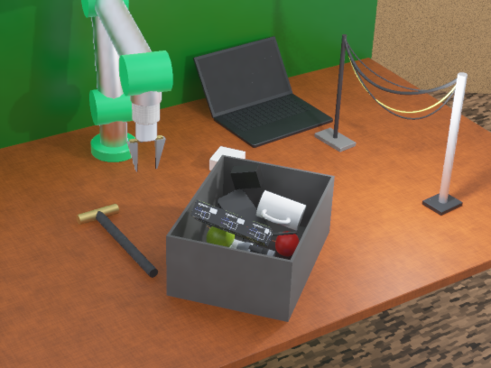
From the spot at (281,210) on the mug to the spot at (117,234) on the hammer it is 0.42 m.
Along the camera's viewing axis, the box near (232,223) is 2.48 m out.
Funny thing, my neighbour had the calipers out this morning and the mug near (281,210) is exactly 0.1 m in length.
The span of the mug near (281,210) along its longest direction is 0.1 m.
